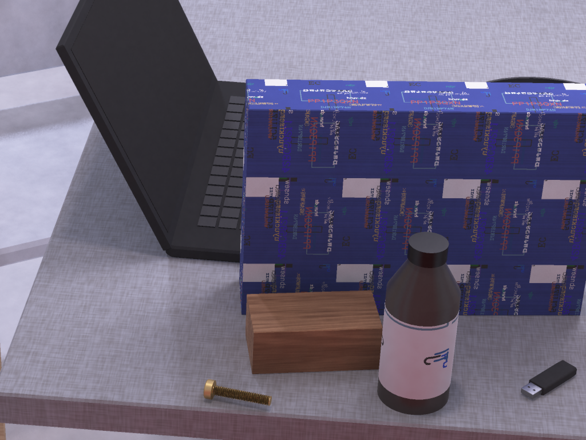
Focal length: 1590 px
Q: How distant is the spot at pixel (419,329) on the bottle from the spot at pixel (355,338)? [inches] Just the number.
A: 3.3
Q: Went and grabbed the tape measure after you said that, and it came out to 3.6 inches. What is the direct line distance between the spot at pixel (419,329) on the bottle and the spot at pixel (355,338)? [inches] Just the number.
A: 3.6
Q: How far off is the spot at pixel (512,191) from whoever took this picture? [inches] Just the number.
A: 54.7
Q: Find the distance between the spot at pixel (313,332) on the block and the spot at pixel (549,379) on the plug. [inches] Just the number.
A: 8.2
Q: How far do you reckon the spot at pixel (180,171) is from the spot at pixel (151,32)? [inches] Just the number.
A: 6.2
